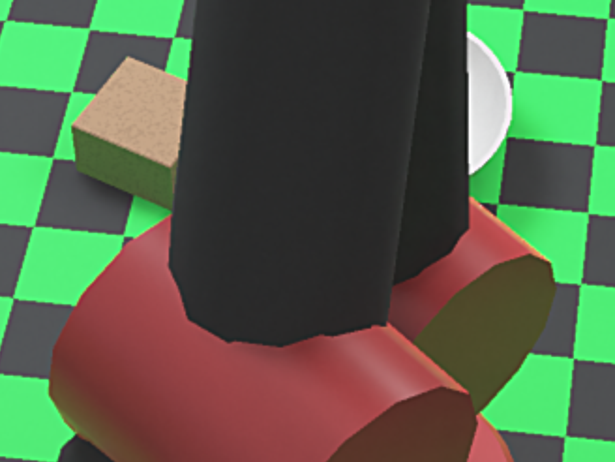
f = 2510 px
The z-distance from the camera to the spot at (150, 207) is 1319 millimetres.
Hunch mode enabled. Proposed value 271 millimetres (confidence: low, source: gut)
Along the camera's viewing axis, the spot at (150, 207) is 1319 millimetres out.
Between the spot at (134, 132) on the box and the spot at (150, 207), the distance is 43 millimetres.
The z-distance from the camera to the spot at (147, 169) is 1300 millimetres.
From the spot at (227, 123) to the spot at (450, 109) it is 144 millimetres.
